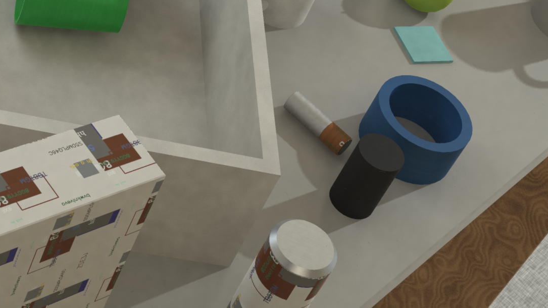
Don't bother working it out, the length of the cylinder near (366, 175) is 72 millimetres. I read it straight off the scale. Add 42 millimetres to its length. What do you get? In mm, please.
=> 114 millimetres
